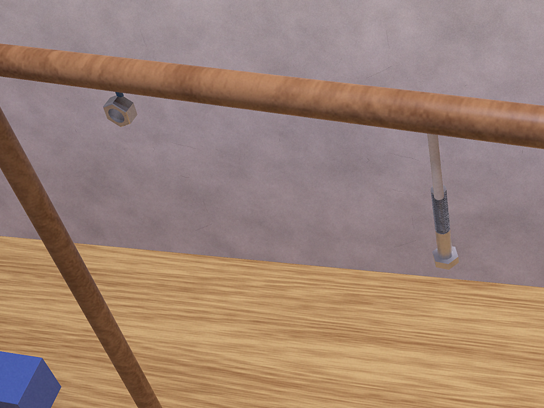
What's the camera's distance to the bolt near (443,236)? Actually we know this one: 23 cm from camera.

The answer is 23 cm.

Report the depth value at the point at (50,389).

The camera is 54.3 cm from the point at (50,389).

